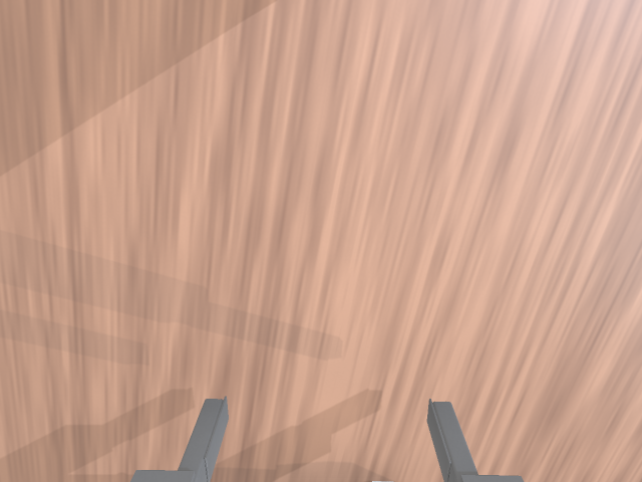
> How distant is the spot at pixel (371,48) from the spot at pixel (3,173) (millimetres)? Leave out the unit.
128
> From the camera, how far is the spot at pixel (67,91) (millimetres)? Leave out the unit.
136
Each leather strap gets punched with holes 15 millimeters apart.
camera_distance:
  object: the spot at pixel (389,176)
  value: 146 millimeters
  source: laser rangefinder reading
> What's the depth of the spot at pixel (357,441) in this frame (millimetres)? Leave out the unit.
190
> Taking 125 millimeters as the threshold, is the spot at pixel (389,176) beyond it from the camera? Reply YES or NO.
YES
